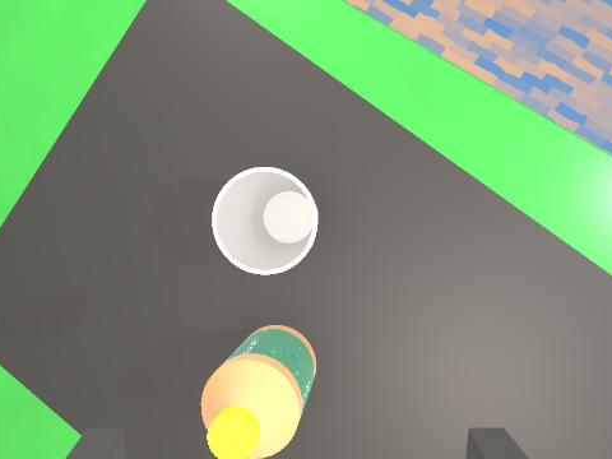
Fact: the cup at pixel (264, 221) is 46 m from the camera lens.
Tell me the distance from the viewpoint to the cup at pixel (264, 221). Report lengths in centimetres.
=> 46 m can't be right. It looks like about 46 cm.
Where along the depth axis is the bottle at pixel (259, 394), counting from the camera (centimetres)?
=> 34.2 cm
